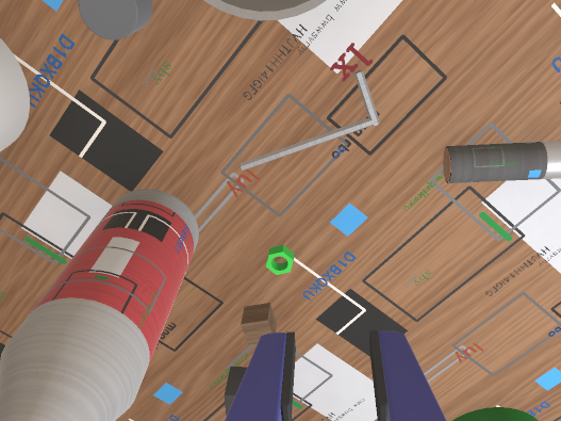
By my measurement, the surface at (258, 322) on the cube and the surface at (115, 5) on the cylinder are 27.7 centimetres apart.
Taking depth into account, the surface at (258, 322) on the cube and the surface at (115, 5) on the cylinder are 27.7 centimetres apart.
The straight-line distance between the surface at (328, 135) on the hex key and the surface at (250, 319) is 18.4 centimetres.
